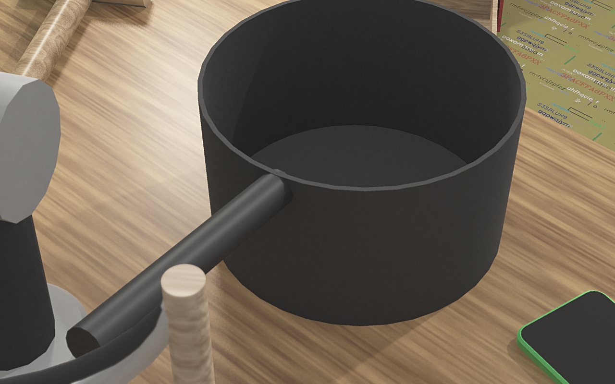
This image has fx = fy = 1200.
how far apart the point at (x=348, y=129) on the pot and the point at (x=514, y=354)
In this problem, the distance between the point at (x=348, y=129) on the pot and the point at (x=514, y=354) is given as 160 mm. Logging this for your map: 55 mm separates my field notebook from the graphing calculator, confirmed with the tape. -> 160 mm
